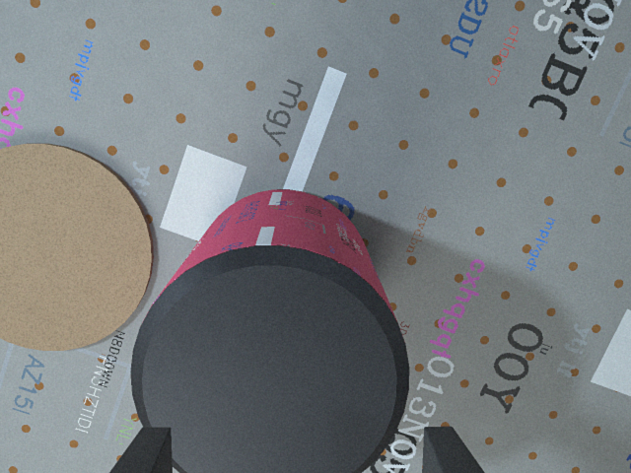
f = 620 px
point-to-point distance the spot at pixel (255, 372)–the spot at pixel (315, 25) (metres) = 0.15
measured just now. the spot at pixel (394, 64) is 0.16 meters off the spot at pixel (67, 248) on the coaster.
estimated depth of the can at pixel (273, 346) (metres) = 0.16
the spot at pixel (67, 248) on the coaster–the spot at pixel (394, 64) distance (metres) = 0.16
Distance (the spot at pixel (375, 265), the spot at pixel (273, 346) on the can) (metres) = 0.12
